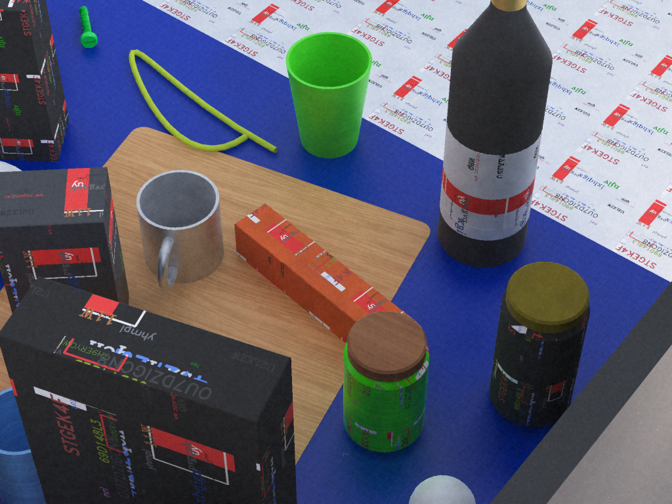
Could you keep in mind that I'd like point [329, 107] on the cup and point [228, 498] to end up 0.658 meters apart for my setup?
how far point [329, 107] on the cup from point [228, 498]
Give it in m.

about 0.516 meters

